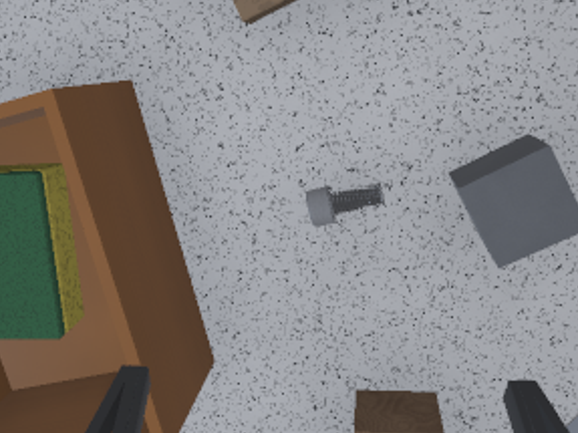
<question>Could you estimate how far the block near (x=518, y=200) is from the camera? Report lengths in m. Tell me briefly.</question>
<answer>Approximately 0.29 metres.</answer>
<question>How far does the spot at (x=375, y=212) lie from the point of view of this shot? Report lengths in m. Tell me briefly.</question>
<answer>I'd say 0.34 metres.</answer>
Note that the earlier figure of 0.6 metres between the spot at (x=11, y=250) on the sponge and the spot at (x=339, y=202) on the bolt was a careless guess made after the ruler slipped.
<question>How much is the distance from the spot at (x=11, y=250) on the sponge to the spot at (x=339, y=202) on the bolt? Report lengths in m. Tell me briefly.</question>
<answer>Estimated: 0.17 metres.</answer>
